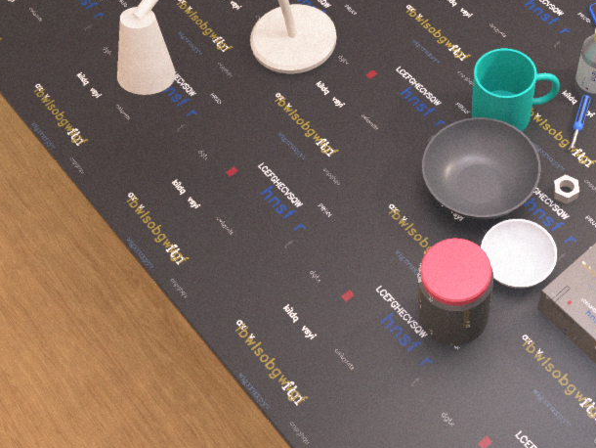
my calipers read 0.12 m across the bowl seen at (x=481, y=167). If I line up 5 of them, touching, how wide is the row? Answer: That would be 0.6 m.
